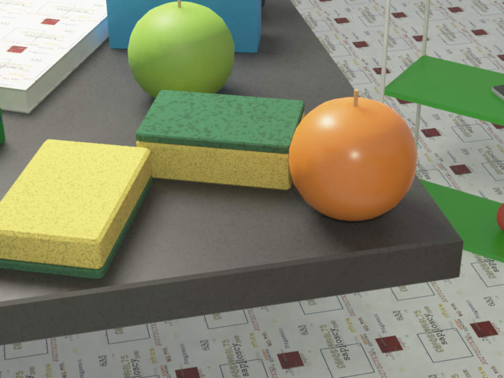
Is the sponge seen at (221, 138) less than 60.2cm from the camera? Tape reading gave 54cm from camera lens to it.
Yes.
